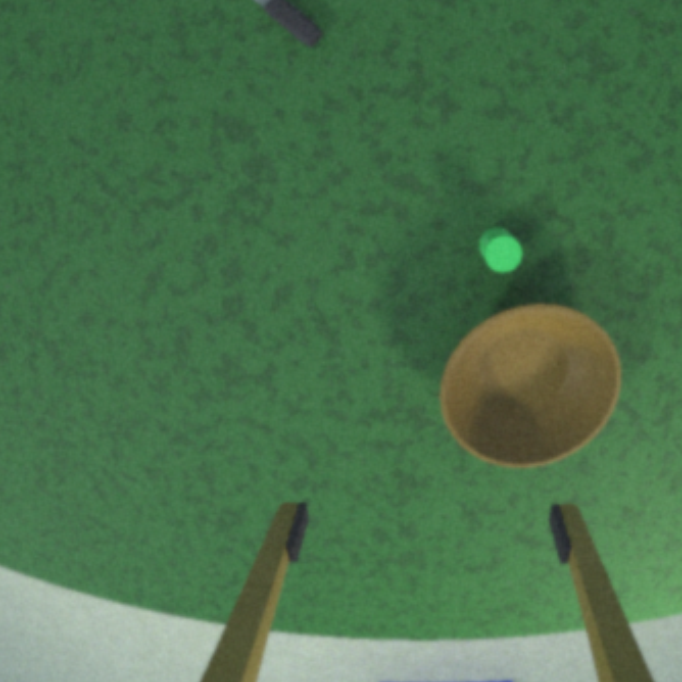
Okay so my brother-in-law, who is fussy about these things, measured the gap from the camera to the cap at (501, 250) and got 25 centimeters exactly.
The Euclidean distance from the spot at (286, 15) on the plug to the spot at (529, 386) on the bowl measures 25.8 centimeters.
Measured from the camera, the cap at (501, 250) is 25 centimeters away.
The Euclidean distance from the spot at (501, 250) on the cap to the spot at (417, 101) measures 9.2 centimeters.
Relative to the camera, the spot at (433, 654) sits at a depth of 147.7 centimeters.
